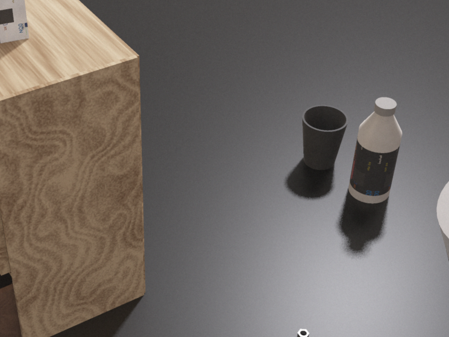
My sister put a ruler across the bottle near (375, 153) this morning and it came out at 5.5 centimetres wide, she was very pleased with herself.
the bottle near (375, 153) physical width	5.5 centimetres
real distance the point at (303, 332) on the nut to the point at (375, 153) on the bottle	27.2 centimetres
